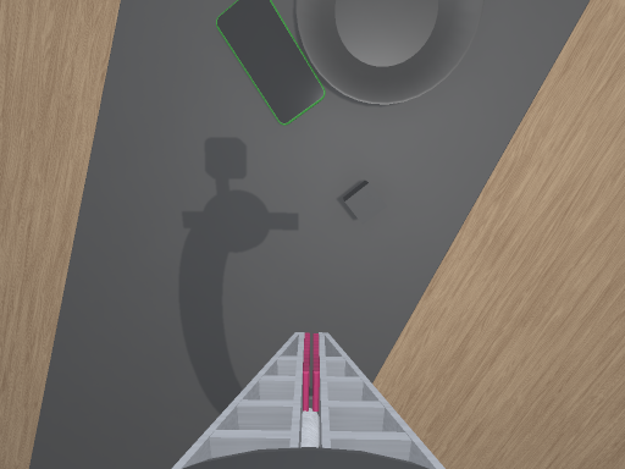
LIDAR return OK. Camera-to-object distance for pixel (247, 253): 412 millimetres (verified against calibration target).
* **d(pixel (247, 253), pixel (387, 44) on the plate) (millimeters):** 309
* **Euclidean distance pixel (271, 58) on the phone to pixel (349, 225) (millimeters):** 221
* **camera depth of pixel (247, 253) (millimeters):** 412
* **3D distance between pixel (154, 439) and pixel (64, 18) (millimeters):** 1297
